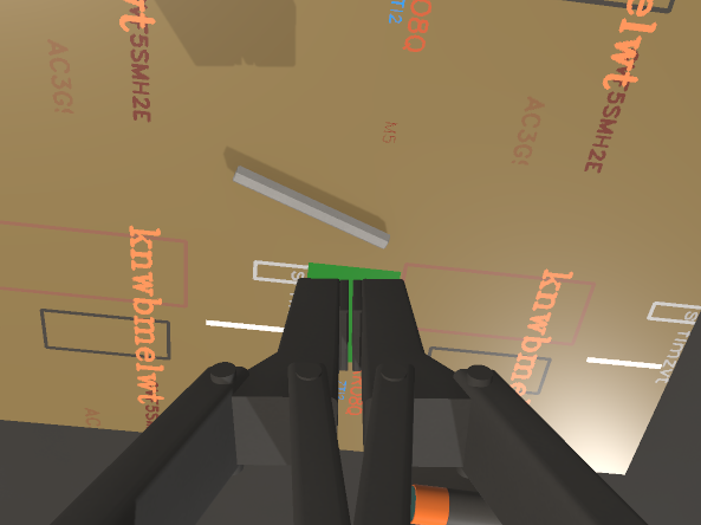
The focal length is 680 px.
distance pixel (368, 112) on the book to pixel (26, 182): 96 mm
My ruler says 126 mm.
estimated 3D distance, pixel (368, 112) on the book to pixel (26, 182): 126 mm
